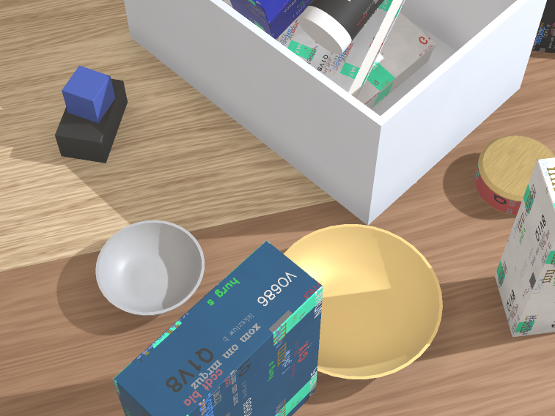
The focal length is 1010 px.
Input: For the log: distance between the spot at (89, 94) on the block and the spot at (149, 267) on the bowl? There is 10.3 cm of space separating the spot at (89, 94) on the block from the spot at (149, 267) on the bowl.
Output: 10.3 cm
